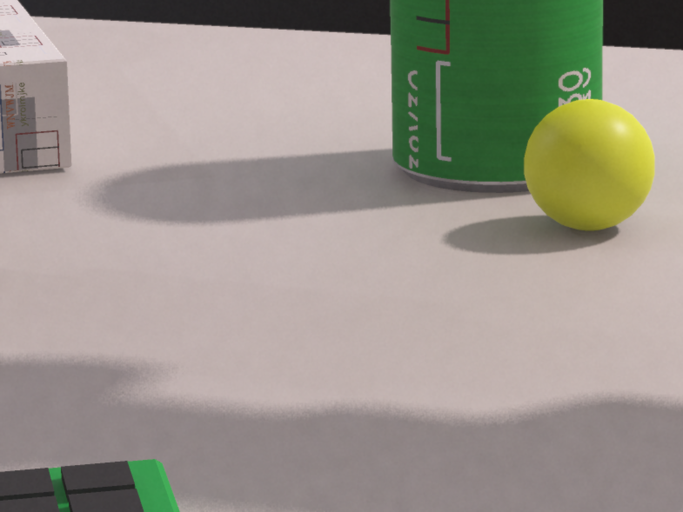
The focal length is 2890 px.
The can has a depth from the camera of 972 mm.
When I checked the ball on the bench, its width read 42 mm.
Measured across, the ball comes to 42 mm.
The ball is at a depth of 927 mm.
